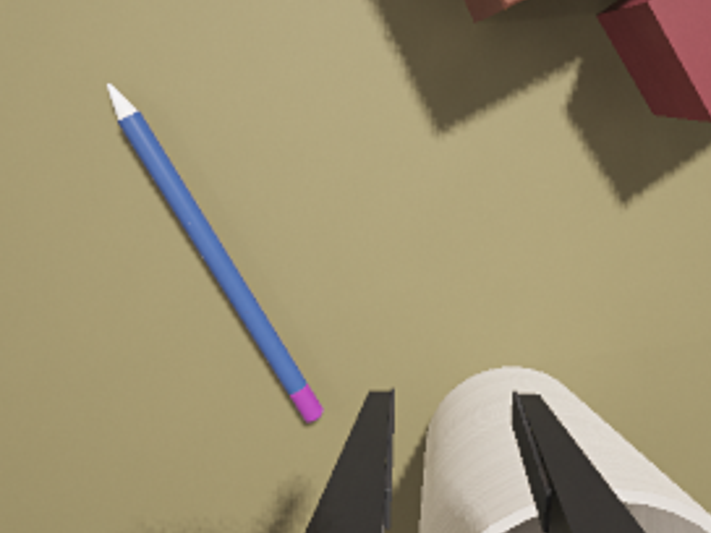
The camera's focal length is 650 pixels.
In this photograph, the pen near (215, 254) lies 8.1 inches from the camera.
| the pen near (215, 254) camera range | 8.1 inches. |
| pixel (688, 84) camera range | 6.4 inches. |
